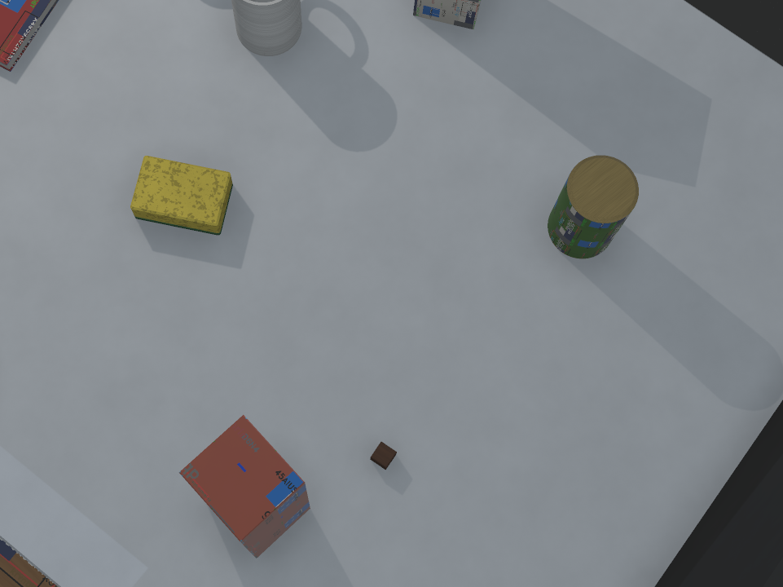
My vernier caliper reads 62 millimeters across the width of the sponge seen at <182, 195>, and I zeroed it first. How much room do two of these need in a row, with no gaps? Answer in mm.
124
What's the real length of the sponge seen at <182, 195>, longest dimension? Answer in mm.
92
